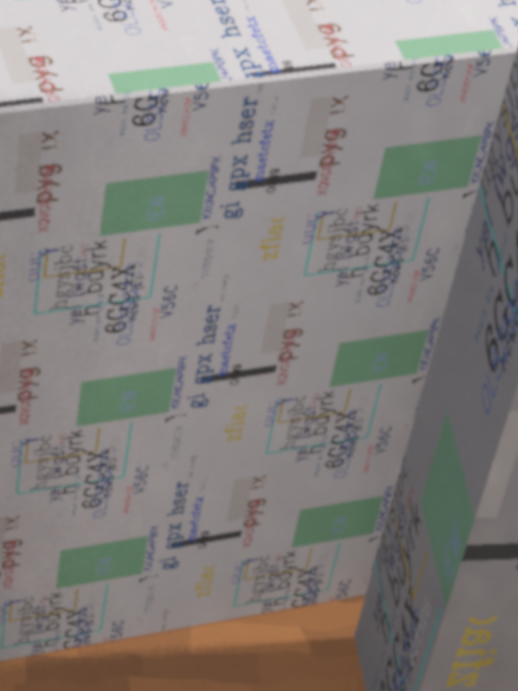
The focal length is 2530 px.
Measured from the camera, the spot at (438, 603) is 61 centimeters away.
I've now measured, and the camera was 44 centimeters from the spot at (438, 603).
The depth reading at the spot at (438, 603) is 44 centimeters.
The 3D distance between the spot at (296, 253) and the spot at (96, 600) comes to 9 centimeters.
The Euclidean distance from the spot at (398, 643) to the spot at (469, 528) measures 5 centimeters.
